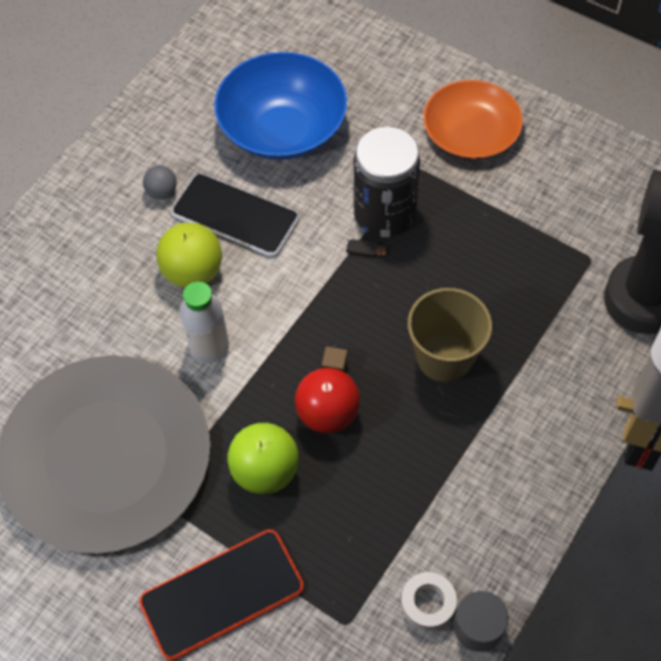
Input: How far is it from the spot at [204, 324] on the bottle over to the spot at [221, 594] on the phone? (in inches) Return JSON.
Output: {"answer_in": 11.4}
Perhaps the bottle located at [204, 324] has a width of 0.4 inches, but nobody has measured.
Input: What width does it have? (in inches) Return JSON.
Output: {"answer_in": 1.8}
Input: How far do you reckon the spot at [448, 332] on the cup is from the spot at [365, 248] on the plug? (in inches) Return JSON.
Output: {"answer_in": 5.9}
